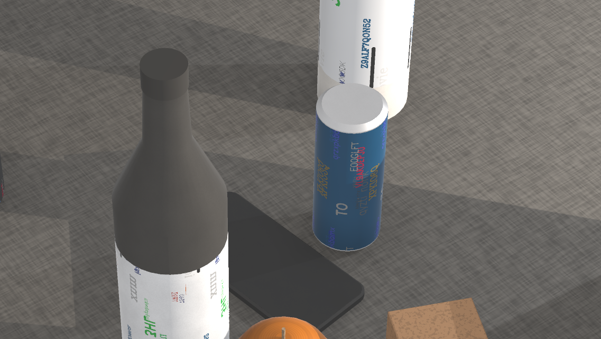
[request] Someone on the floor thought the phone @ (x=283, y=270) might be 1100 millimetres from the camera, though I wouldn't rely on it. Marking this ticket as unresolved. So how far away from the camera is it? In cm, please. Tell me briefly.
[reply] It's roughly 146.2 cm from the lens.
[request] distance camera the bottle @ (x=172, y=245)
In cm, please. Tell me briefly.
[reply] About 124.7 cm.
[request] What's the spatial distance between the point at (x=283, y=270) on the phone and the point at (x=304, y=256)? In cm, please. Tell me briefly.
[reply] It comes to 2.2 cm.
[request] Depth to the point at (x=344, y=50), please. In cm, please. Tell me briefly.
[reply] About 154 cm from the camera.
